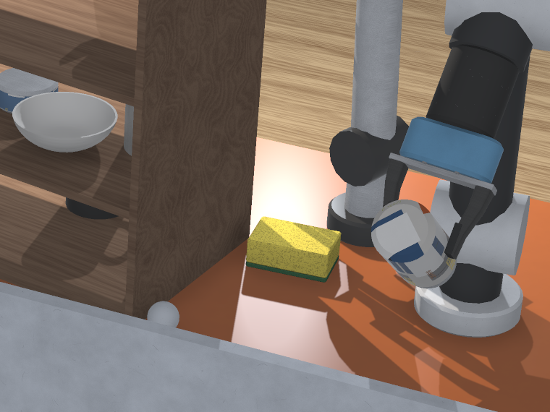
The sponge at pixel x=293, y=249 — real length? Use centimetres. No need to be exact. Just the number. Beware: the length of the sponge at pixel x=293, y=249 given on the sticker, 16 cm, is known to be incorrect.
12
